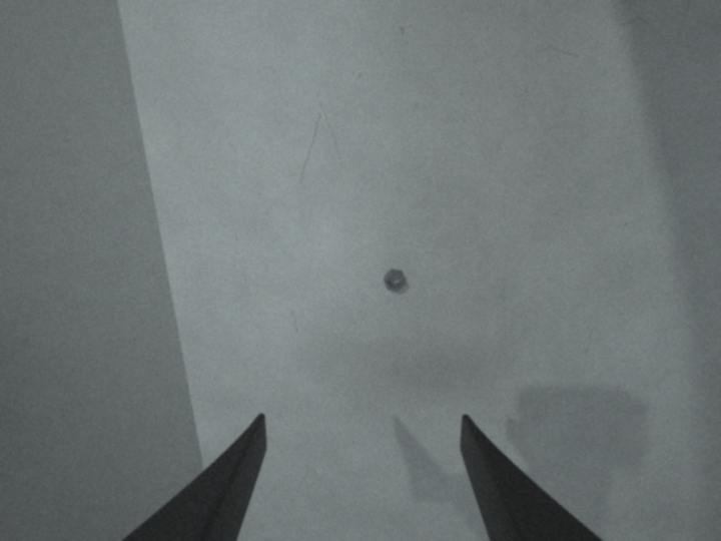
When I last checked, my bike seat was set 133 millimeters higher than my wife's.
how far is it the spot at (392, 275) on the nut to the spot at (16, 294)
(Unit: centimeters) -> 138.9 centimeters
